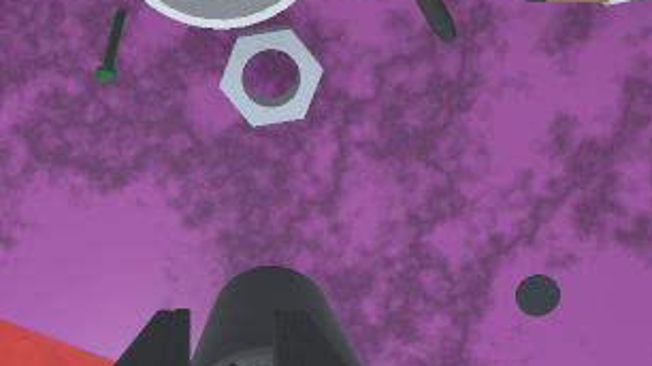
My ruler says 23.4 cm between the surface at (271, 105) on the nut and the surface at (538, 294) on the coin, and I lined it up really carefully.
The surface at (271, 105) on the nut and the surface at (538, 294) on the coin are 23.4 cm apart.
